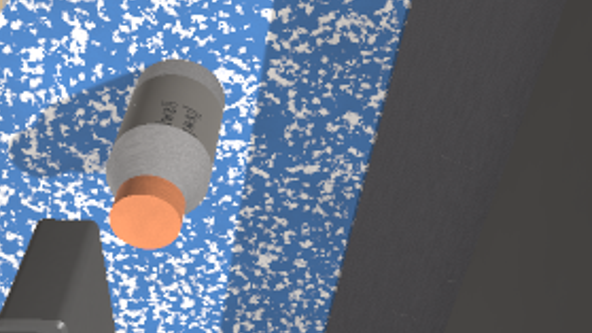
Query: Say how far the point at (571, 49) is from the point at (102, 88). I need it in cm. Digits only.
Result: 75
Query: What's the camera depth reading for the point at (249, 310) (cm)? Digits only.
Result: 54
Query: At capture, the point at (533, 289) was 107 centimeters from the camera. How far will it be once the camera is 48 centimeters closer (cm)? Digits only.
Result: 59
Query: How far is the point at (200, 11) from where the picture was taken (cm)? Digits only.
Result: 42
